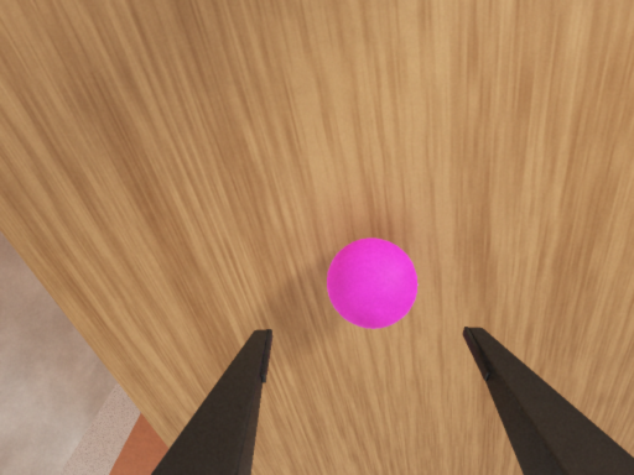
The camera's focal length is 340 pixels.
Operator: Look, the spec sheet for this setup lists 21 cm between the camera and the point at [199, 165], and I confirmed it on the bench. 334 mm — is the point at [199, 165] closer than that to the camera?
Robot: Yes.
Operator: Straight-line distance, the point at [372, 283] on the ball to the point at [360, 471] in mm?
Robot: 319 mm.
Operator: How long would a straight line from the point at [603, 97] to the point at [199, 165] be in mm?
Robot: 230 mm.
